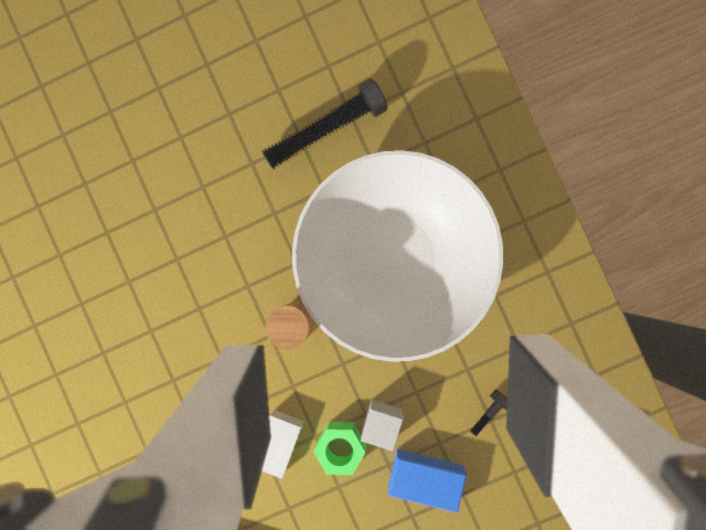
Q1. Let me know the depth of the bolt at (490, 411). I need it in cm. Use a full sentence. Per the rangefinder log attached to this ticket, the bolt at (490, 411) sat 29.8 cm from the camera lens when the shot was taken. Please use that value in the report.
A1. The bolt at (490, 411) has a depth from the camera of 29.8 cm.

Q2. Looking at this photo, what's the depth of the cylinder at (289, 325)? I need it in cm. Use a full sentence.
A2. The z-distance from the camera to the cylinder at (289, 325) is 26.8 cm.

